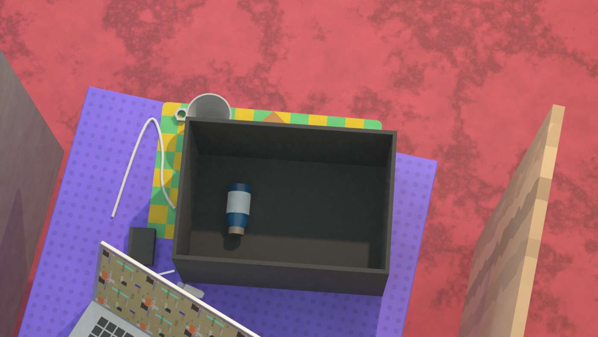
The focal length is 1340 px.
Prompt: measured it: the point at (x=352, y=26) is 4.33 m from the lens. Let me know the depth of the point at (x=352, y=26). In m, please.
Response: 4.33 m

